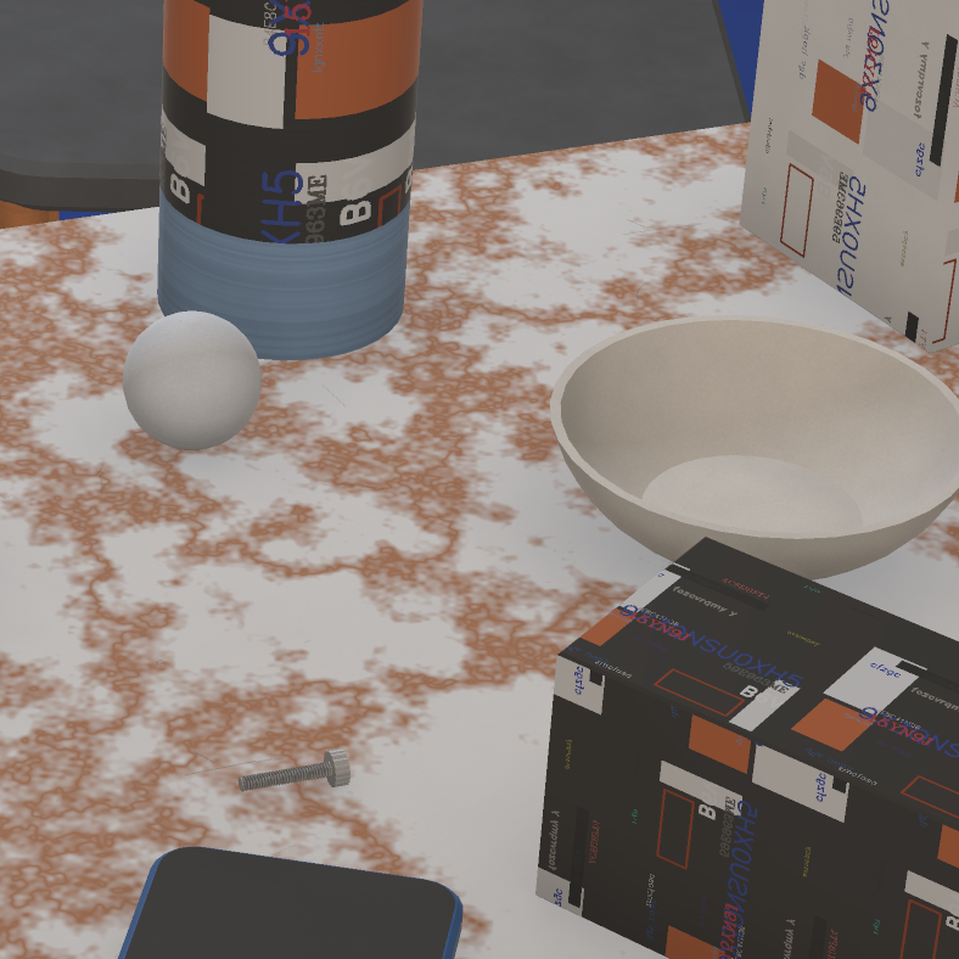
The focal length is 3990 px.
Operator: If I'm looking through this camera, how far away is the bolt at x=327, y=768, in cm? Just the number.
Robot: 101.4
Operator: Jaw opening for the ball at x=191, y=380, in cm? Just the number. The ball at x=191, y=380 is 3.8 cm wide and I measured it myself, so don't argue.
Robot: 3.8
